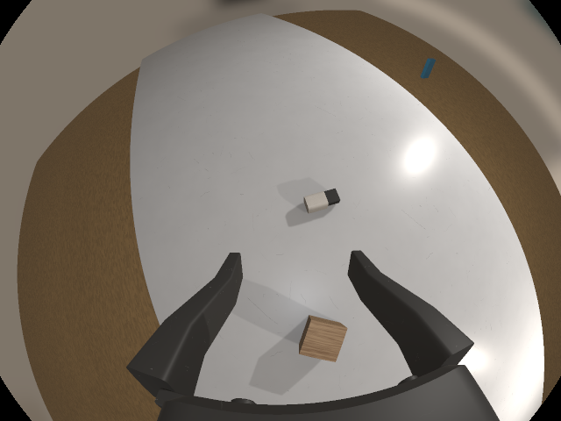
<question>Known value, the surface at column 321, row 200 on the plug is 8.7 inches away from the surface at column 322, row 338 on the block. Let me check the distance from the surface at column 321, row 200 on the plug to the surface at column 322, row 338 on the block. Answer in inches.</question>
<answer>8.7 inches</answer>
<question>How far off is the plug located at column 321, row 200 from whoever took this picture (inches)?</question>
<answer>Approximately 13.5 inches</answer>
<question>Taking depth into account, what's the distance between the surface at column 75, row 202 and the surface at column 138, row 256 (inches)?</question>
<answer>Approximately 74.3 inches</answer>
